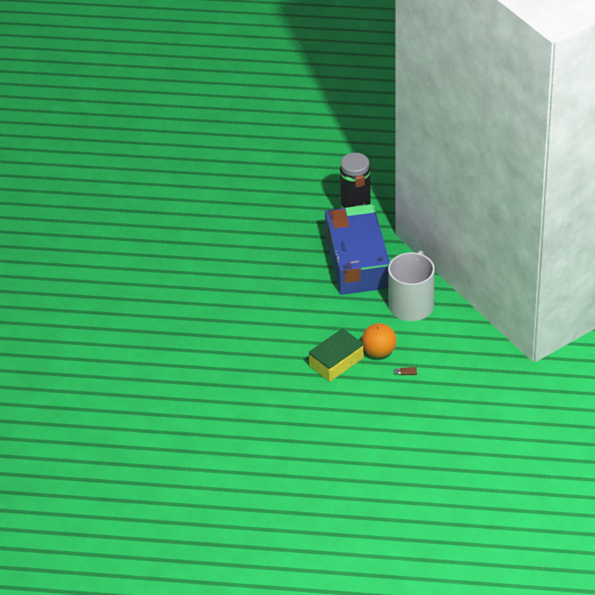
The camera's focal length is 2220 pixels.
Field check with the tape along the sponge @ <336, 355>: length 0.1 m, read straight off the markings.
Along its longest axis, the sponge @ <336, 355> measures 0.1 m.
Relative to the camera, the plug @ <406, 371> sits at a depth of 4.2 m.
